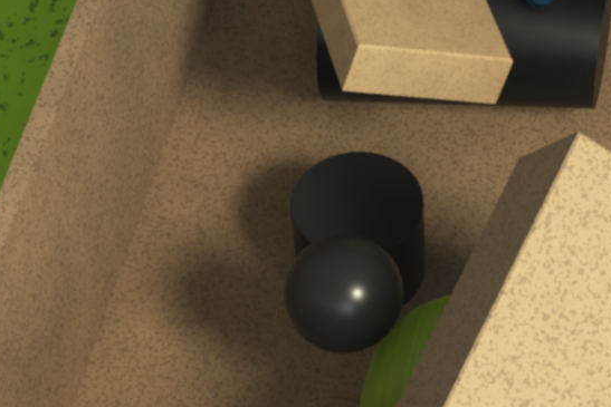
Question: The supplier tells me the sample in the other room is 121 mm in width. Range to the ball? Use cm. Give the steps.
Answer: Actual size ≈ 3.9 cm
Endpoints: (284, 293), (402, 293)
Apparent size = 402 - 284 = 118 px
Focal length ≈ 2140 px
Distance = focal length × actual size / apparent size = 2140 × 3.9 / 118 = 70.7 cm
